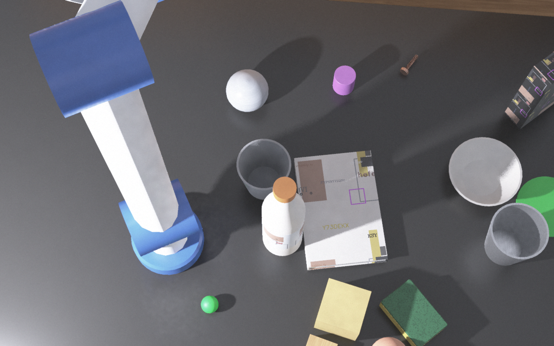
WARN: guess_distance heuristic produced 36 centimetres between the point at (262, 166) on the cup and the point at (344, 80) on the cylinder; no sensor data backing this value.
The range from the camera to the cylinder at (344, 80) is 135.6 centimetres.
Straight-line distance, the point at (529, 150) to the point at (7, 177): 81.8 centimetres.
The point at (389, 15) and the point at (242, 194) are 39.7 centimetres apart.
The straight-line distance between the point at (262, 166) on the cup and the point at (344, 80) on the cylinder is 18.7 centimetres.
